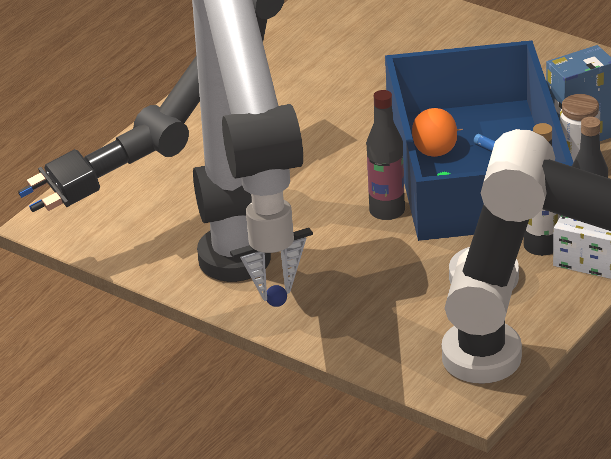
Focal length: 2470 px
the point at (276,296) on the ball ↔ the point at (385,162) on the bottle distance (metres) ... 0.49
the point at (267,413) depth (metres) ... 4.84
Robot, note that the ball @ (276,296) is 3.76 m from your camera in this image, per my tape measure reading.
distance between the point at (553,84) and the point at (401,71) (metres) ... 0.29
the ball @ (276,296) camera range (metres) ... 3.76
